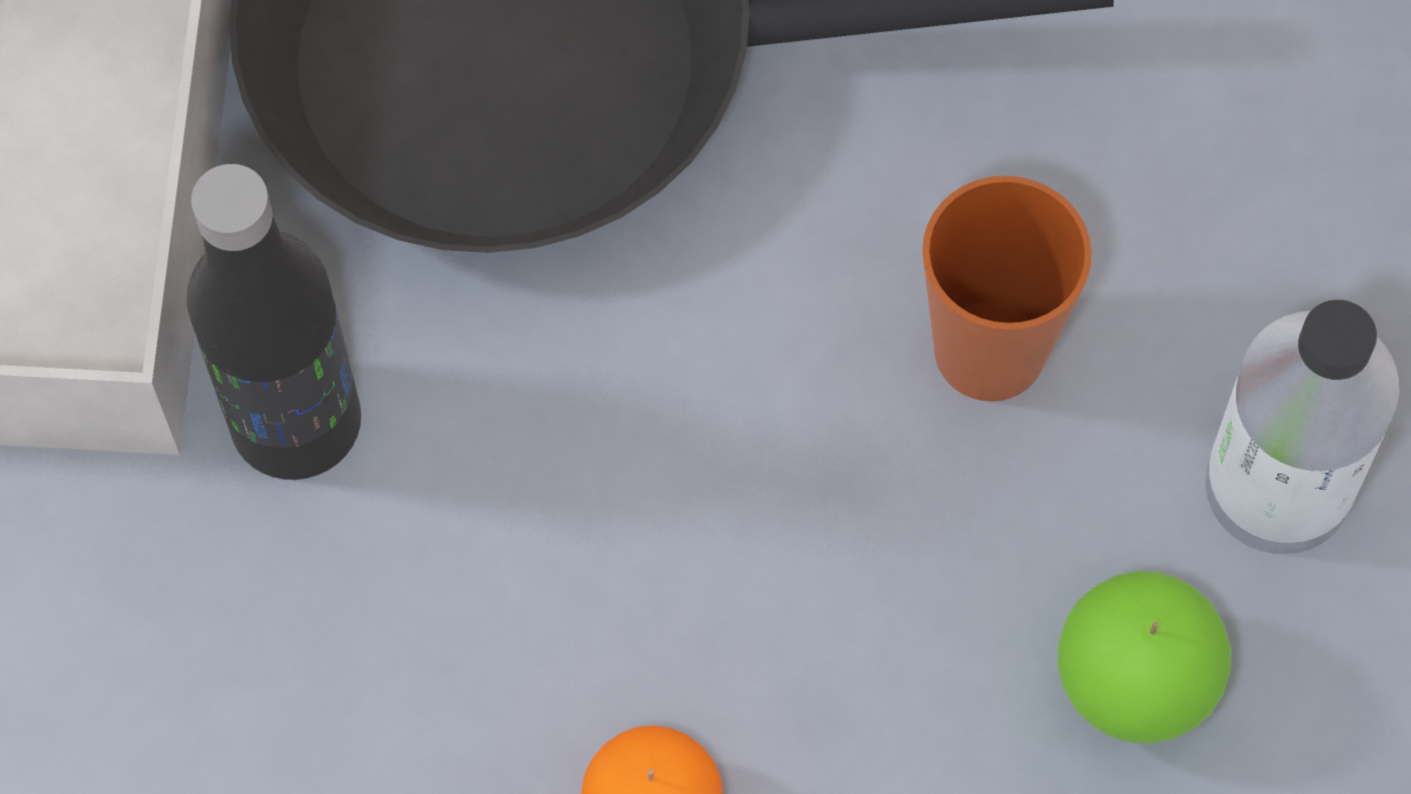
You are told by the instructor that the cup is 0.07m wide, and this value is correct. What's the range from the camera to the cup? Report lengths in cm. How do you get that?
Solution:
True span = 7.0 cm (your figure)
Opposite edges: (922, 248), (1065, 320)
Span in pixels = √((1065 - 922)² + (320 - 248)²) = 160 px
Focal length ≈ 3550 px
Depth = focal length · true span / span in pixels = 3550 · 7.0 / 160 = 155.3 cm
